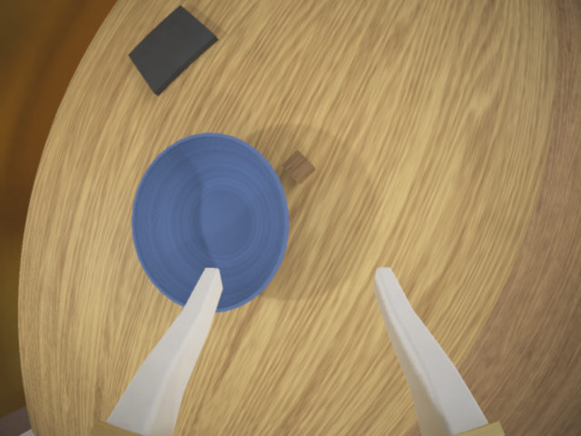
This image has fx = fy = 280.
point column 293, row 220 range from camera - 245 mm
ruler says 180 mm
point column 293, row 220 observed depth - 180 mm
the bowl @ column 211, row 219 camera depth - 188 mm
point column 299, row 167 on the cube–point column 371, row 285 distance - 87 mm
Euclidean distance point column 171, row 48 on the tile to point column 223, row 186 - 135 mm
